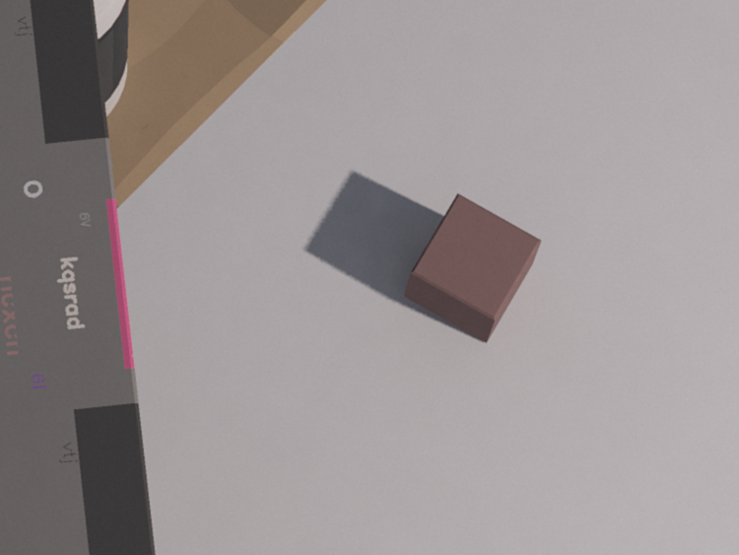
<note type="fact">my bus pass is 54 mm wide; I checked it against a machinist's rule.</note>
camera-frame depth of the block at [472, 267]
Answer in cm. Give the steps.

True size ~ 2.9 cm
Edges: (427, 242), (515, 292)
Apparent size = sqrt((515 - 427)**2 + (292 - 242)**2) = 101 px
Focal length ~ 4140 px
Distance = focal length * true size / apparent size = 4140 * 2.9 / 101 = 118.9 cm
